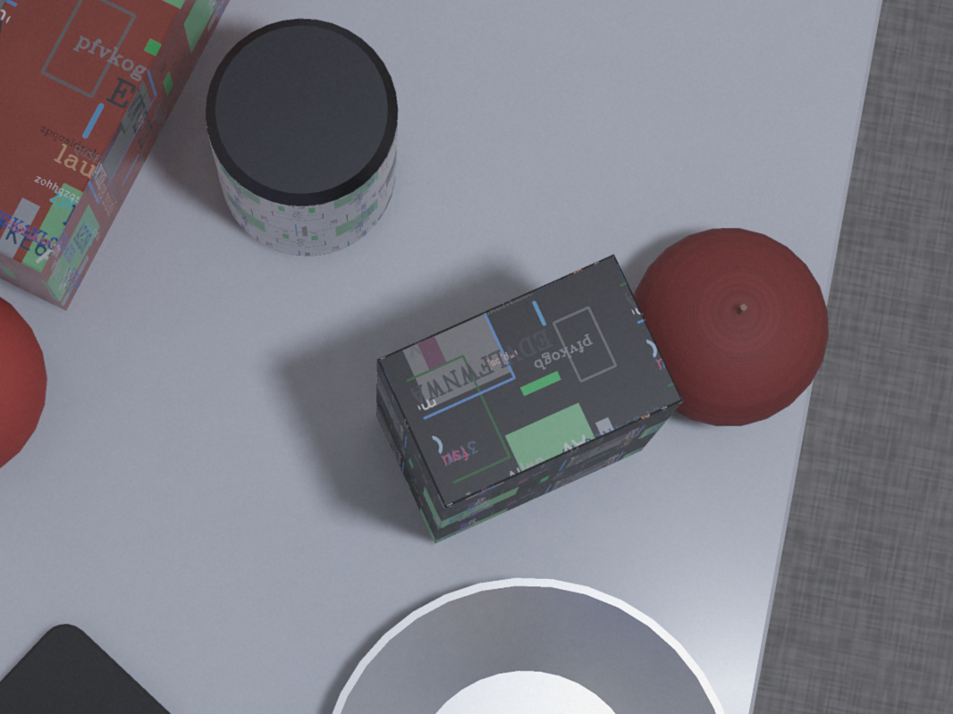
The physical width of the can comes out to 3 in.
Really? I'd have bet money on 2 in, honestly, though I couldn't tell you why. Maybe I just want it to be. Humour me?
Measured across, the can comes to 3 in.
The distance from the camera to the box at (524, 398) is 38 in.
